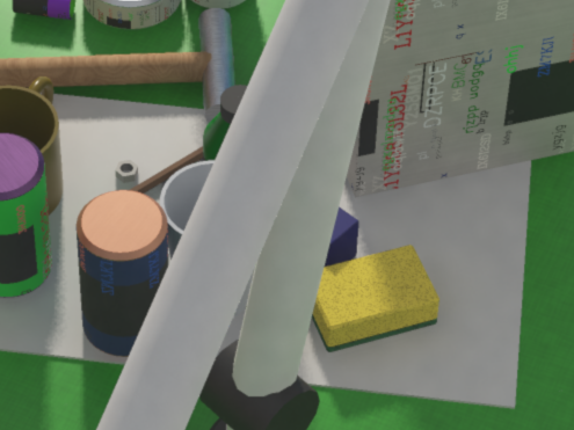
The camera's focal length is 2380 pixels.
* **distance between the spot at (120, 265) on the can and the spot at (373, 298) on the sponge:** 0.21m
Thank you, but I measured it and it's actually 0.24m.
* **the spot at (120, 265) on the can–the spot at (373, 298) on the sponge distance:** 0.24m
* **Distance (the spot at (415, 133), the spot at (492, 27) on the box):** 0.14m
